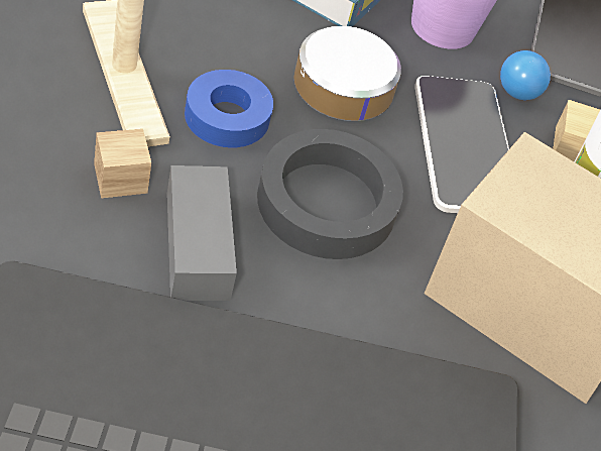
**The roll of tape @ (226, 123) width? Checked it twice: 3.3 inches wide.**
The roll of tape @ (226, 123) measures 3.3 inches across.

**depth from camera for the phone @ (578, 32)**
Along the camera's viewing axis, the phone @ (578, 32) is 52.9 inches out.

